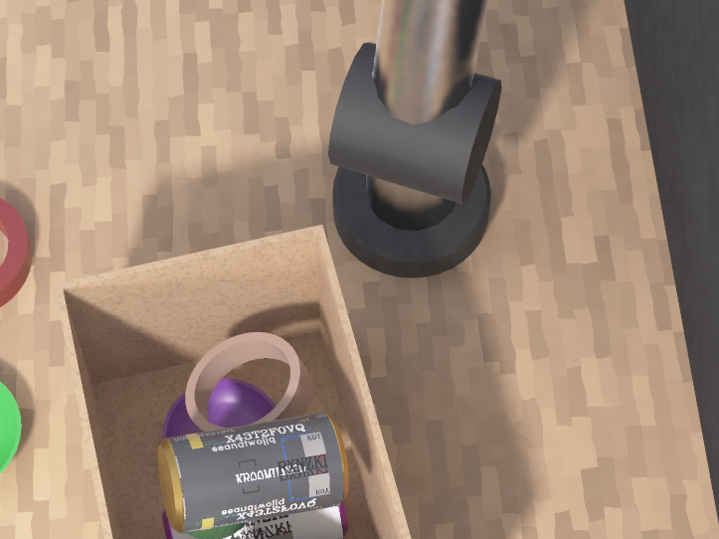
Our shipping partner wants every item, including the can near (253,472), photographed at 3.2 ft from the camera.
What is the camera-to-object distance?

Roughly 4.1 ft

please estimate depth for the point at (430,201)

Roughly 4.8 ft

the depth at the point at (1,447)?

Roughly 4.7 ft

